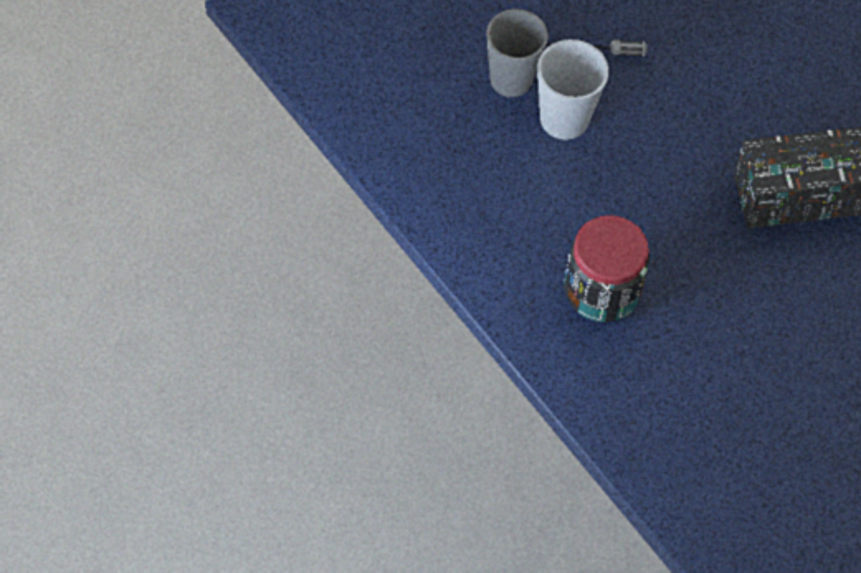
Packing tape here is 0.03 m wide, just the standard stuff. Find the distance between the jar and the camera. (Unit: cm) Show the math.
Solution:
Real size ≈ 11.8 cm
Edges: (596, 321), (617, 217)
Size in pixels = √((617 − 596)² + (321 − 217)²) = 106 px
Focal length ≈ 2720 px
Distance = focal length × real size / size in pixels = 2720 × 11.8 / 106 = 302.8 cm
